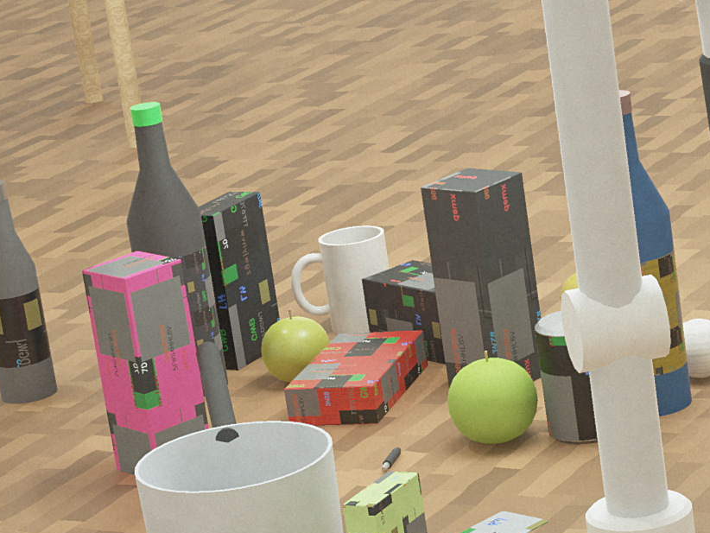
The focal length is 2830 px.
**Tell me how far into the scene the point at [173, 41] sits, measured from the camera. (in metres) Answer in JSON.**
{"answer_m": 4.8}

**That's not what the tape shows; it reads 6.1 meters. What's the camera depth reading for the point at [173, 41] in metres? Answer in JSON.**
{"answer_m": 6.1}

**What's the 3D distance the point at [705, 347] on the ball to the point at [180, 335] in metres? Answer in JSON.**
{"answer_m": 0.6}

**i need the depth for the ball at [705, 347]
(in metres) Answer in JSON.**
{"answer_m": 3.4}

